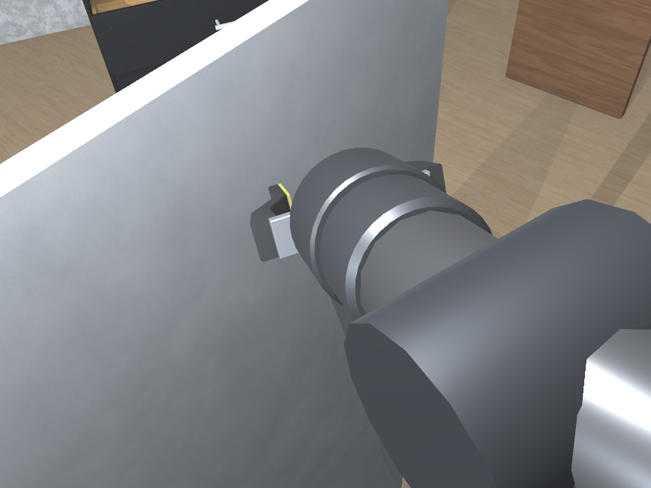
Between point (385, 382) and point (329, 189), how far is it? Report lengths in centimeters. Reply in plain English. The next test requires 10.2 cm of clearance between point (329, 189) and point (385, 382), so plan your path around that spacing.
I get 12.4 cm.
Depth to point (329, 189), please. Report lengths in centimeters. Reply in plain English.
28.1 cm, roughly.
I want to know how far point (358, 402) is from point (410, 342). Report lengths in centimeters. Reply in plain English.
Somewhere around 69.3 cm.
